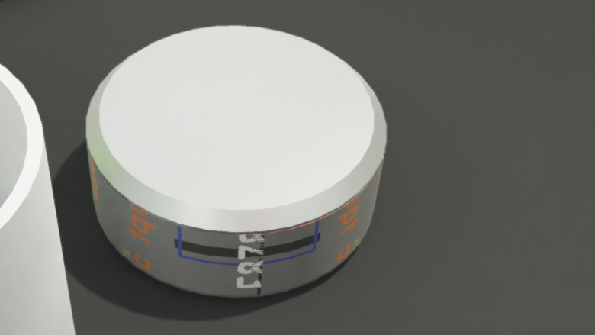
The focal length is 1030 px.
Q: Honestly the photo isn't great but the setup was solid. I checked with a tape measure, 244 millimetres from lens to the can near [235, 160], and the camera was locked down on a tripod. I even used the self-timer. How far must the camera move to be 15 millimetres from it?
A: 229 millimetres
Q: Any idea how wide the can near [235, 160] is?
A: Around 71 millimetres
